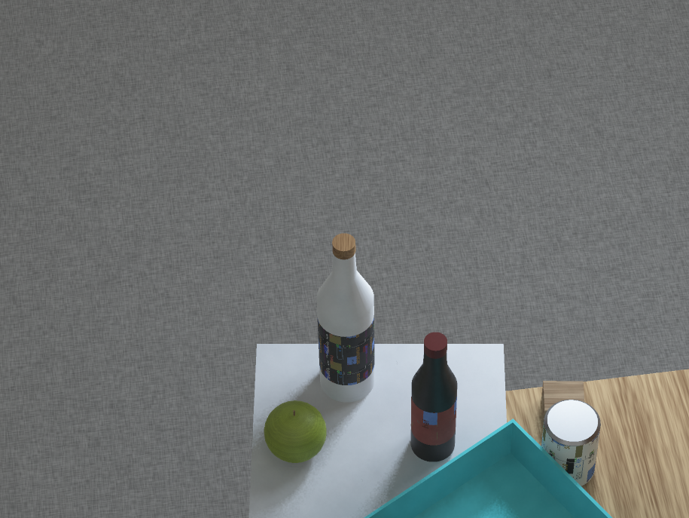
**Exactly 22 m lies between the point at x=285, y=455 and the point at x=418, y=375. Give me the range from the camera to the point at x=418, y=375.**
285 centimeters

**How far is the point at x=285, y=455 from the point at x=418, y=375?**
22 m can't be right. It looks like about 22 centimeters.

